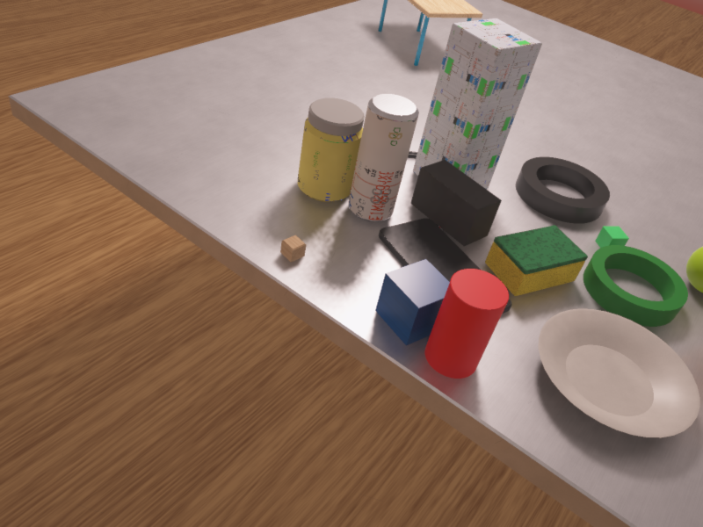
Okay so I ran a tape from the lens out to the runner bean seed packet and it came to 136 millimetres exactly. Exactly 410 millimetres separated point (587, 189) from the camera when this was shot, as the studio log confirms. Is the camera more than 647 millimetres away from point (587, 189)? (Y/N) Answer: N
